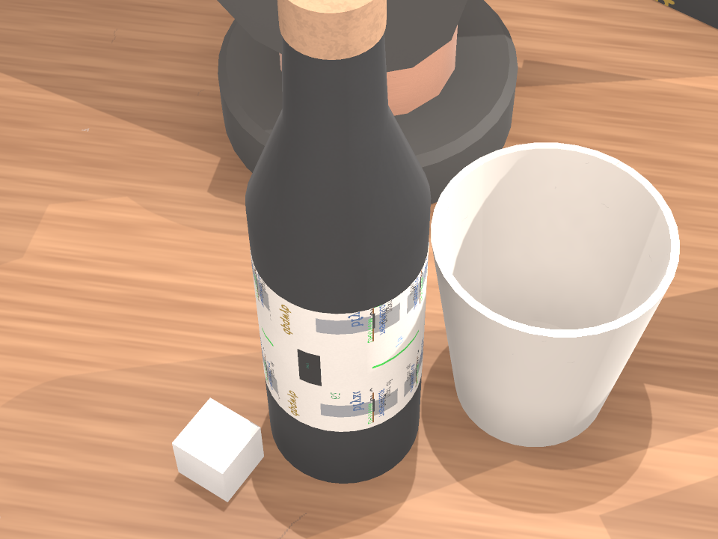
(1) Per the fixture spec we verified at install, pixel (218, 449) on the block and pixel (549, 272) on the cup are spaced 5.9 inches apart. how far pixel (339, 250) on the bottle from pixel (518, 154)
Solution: Straight line: 4.6 inches.
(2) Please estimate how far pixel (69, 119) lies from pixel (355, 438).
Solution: 9.4 inches
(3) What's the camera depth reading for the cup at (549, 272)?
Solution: 21.9 inches.
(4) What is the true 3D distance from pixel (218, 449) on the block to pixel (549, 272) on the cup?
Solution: I get 5.9 inches.
